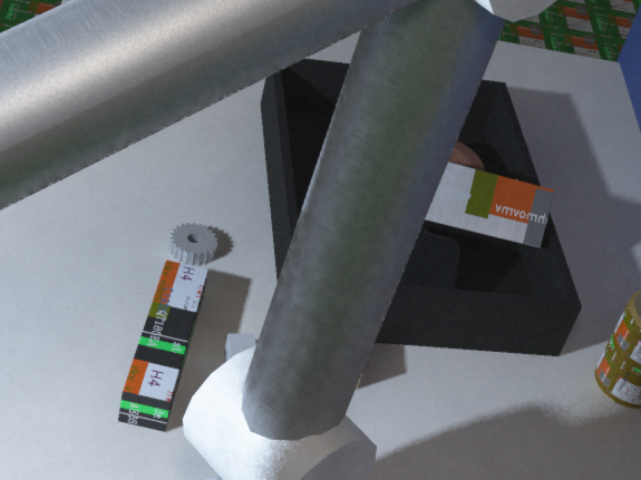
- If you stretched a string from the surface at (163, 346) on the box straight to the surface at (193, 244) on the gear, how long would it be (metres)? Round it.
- 0.18 meters
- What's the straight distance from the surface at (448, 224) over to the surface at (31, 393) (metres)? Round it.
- 0.46 meters
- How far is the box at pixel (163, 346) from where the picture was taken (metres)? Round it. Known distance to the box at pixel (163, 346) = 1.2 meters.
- 1.2 meters
